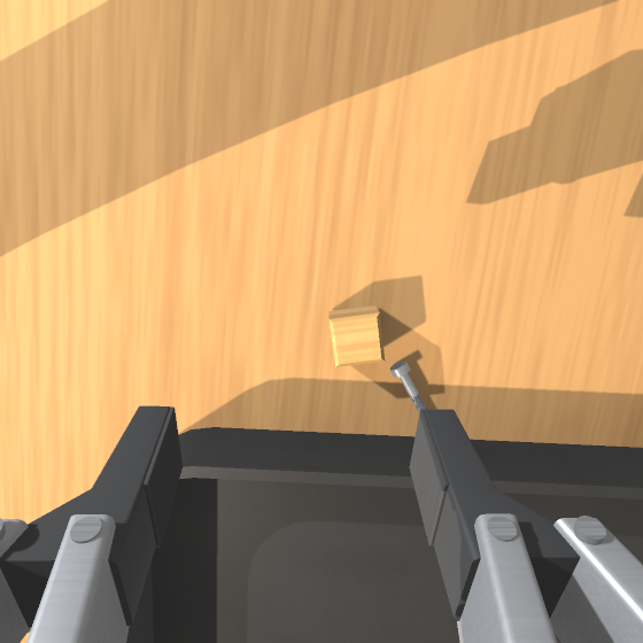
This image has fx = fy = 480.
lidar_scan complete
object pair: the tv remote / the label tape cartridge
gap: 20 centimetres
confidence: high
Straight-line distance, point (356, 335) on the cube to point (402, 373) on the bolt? About 2.9 centimetres.
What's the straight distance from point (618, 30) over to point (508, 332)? My estimate is 11.8 centimetres.
